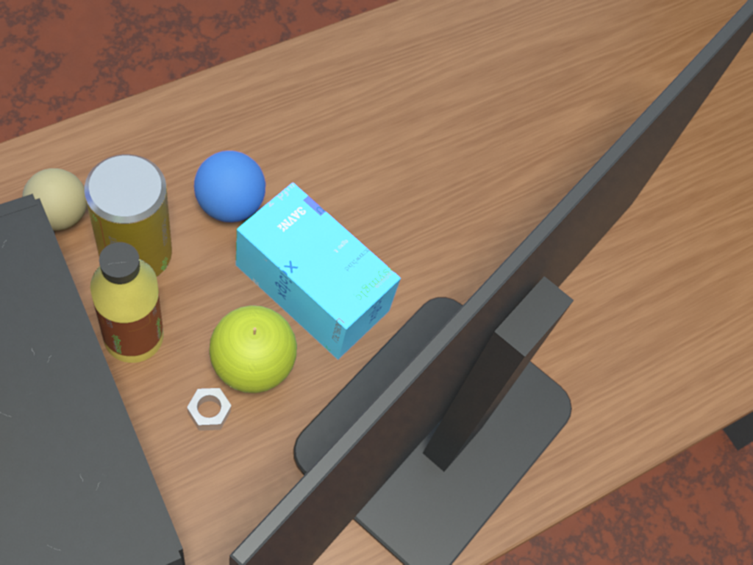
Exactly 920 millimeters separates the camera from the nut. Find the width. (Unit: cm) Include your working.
Depth ≈ 92.0 cm (from the question)
Endpoints: (187, 409), (230, 409)
Span in the image = 230 - 187 = 43 px
Focal length ≈ 1050 px
Physical span = depth × span in the image / focal length = 92.0 × 43 / 1050 = 3.8 cm
